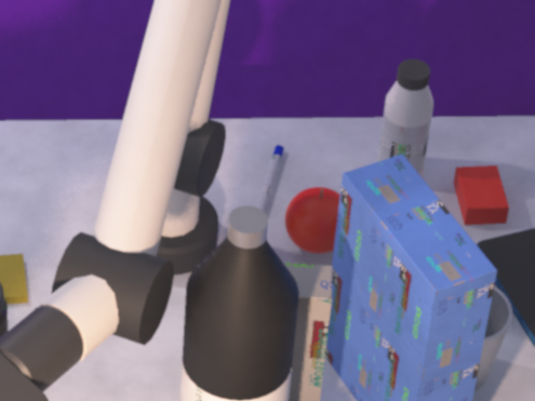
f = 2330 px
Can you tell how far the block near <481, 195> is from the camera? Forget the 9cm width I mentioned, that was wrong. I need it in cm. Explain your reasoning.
Actual size ~ 4.6 cm
Endpoints: (457, 196), (505, 194)
Size in the image = sqrt((505 - 457)**2 + (196 - 194)**2) = 48 px
Distance = focal length * actual size / size in the image = 2330 * 4.6 / 48 = 223.3 cm
